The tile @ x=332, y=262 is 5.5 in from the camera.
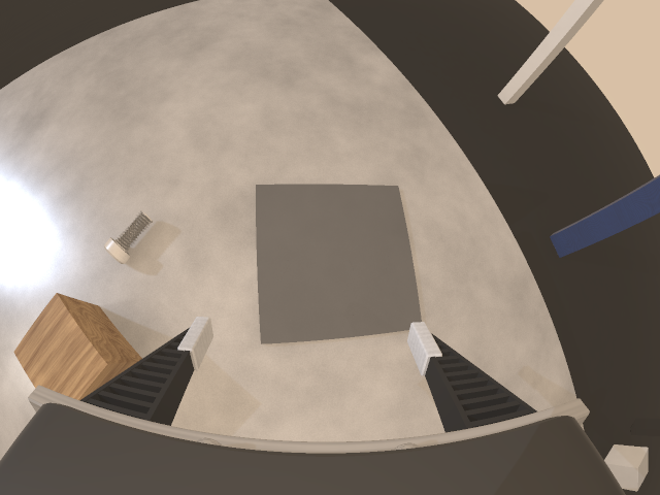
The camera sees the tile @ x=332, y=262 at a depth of 5.5 in.
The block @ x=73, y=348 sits 3 in from the camera.
